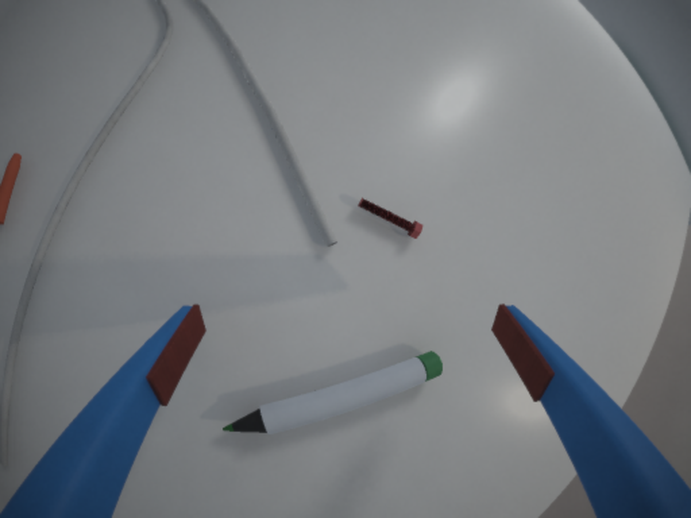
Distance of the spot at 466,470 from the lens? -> About 12.7 centimetres.
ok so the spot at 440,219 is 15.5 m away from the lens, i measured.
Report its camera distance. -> About 15.5 centimetres, going by the photo. Is 15.5 m a typo?
